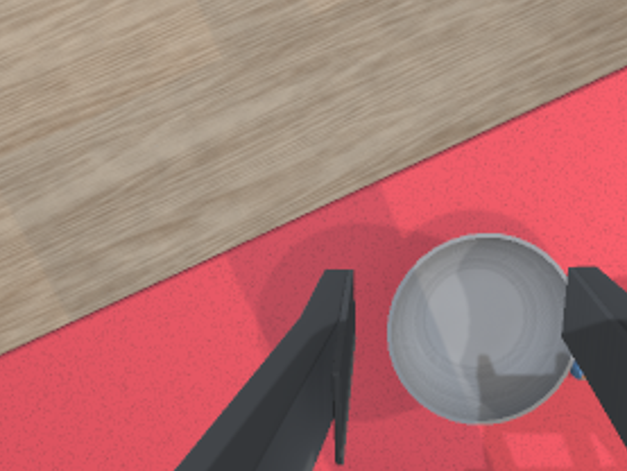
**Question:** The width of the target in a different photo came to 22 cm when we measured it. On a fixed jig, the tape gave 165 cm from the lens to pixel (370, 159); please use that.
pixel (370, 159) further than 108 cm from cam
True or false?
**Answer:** True

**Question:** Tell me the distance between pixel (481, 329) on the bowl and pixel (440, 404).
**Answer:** As the crow flies, pixel (481, 329) on the bowl to pixel (440, 404) is 8 cm.

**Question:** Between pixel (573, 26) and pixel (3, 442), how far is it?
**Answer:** Between pixel (3, 442) and pixel (573, 26), the distance is 170 cm.

